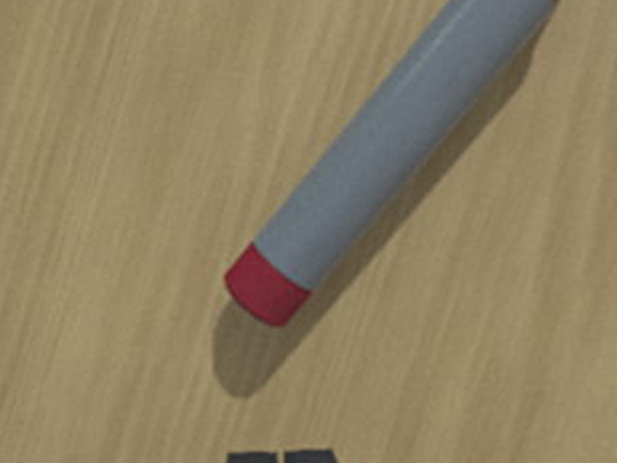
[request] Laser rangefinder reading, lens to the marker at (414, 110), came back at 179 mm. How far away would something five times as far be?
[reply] 895 mm
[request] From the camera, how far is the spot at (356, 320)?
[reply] approx. 203 mm
